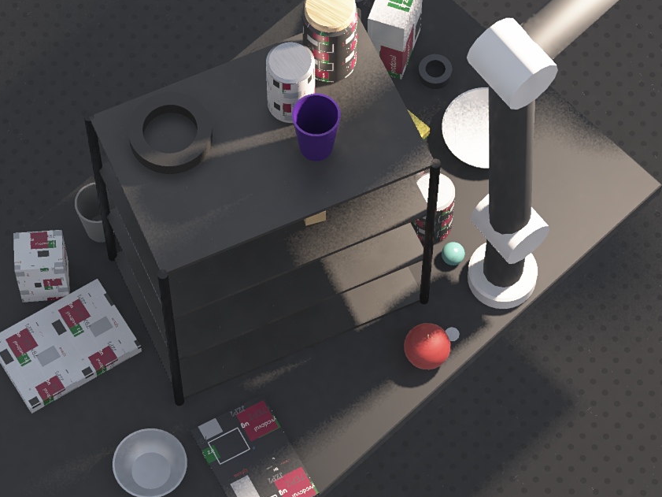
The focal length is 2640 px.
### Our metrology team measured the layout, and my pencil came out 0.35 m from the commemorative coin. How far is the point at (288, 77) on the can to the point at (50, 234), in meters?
0.59

